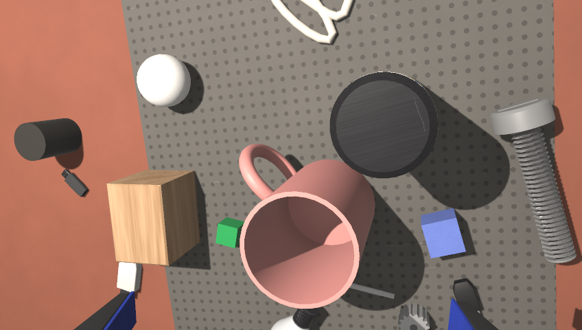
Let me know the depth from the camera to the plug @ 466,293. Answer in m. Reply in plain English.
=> The distance between the lens and the plug @ 466,293 is 0.348 meters.
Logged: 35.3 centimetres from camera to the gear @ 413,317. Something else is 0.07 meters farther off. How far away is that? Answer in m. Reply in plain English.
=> That would be 0.423 meters.
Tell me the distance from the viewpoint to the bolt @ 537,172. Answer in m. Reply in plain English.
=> In camera coordinates, the bolt @ 537,172 has a depth of 0.3 meters.
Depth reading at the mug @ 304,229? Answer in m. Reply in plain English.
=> The range from the camera to the mug @ 304,229 is 0.379 meters.
